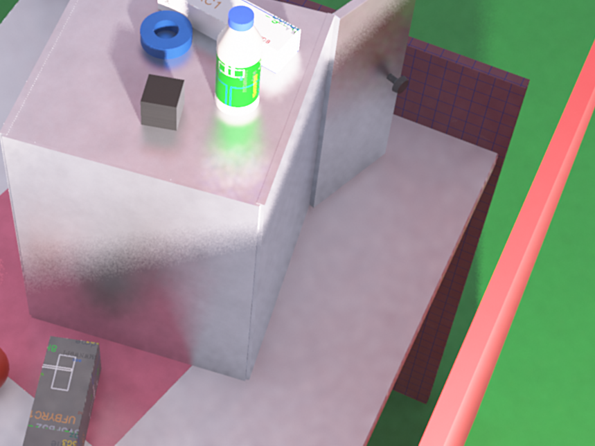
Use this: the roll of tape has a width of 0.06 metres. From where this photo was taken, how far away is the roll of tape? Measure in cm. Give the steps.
Real size ≈ 6.0 cm (your figure)
Edges: (140, 34), (192, 34)
Size in pixels = 192 - 140 = 52 px
Focal length ≈ 1370 px
Depth = focal length × real size / size in pixels = 1370 × 6.0 / 52 = 158.1 cm
